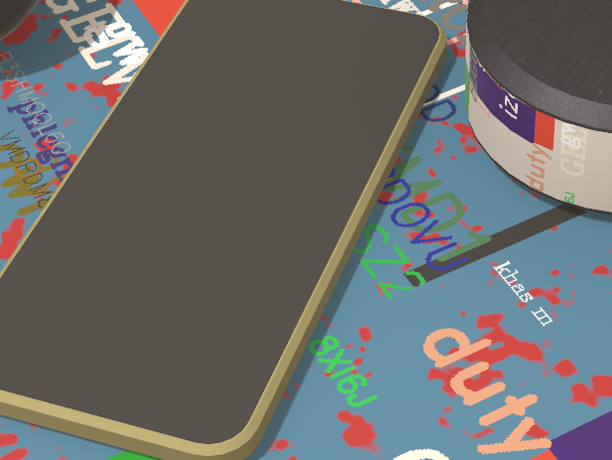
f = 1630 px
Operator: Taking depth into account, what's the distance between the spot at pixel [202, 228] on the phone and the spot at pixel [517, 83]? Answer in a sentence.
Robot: A straight line from the spot at pixel [202, 228] on the phone to the spot at pixel [517, 83] would be 3.2 inches long.
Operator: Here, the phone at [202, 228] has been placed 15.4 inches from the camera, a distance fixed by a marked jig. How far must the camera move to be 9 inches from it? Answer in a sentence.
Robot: That comes to 6.4 inches.
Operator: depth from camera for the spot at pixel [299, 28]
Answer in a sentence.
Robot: The camera is separated from the spot at pixel [299, 28] by 17.4 inches.
